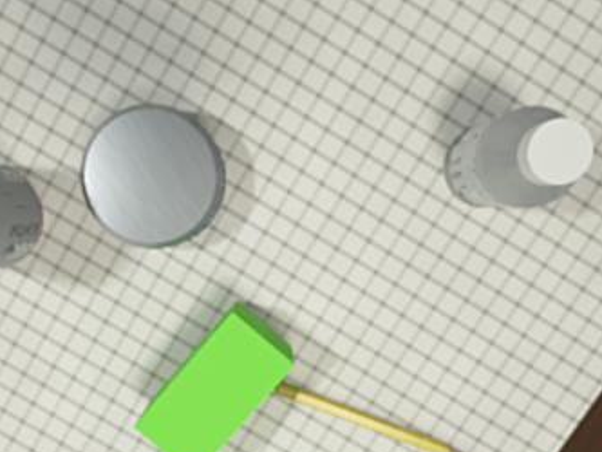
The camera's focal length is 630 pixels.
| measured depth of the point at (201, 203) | 37.2 centimetres |
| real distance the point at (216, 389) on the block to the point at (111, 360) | 9 centimetres |
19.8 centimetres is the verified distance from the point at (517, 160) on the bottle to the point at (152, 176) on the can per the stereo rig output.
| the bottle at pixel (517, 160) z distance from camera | 32 centimetres |
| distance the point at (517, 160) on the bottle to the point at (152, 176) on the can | 19.8 centimetres |
